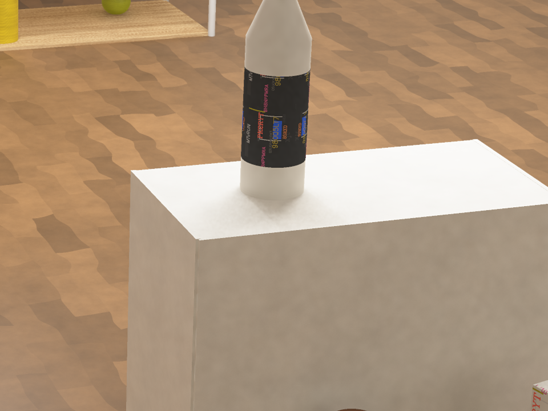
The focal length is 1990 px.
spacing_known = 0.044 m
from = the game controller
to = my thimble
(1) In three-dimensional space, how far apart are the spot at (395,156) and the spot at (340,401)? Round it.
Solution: 0.3 m.
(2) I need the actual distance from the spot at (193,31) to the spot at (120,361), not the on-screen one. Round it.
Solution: 1.6 m.
